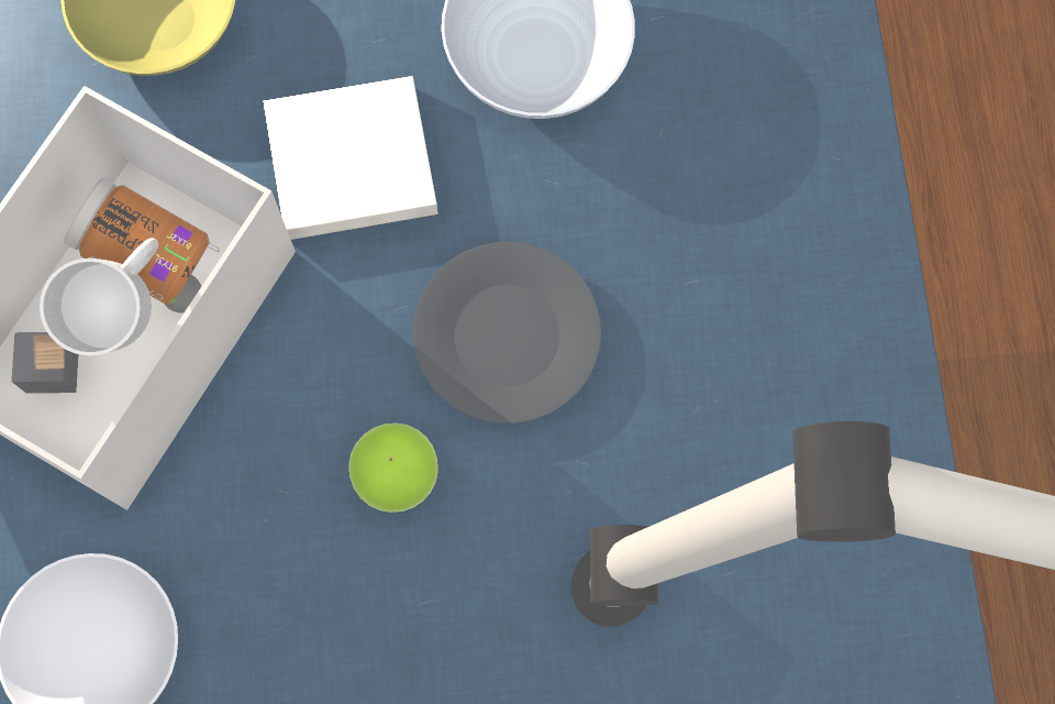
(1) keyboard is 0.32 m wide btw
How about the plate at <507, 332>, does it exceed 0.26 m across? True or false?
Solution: false
